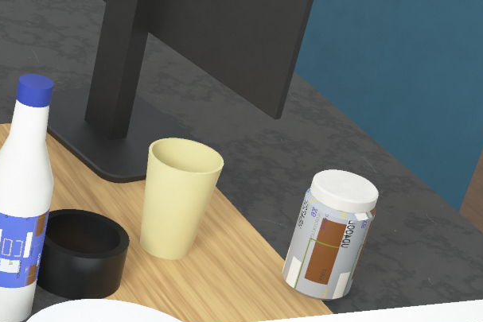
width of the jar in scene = 7 centimetres.
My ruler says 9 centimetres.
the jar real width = 9 centimetres.
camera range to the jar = 166 centimetres.
